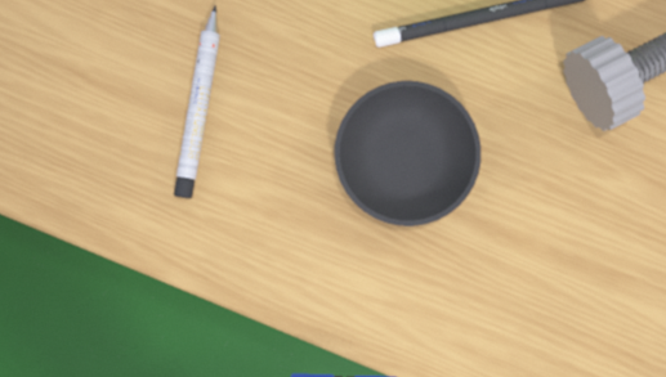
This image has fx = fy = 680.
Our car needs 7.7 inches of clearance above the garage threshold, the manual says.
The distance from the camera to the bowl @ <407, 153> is 15.1 inches.
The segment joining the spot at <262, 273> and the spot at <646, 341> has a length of 8.6 inches.
